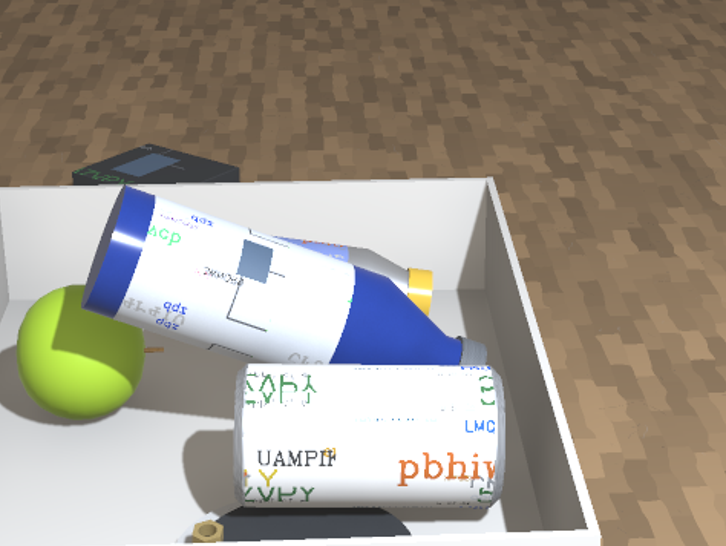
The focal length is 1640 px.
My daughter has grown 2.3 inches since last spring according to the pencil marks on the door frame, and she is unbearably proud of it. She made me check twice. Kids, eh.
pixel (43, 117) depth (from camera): 53.3 inches
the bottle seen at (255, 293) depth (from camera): 30.4 inches
